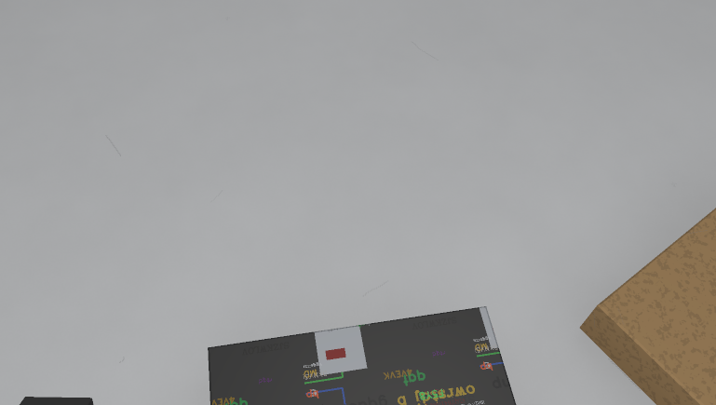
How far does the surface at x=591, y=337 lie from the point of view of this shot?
about 29 centimetres
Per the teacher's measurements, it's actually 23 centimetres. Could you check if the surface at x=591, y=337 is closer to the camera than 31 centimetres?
yes
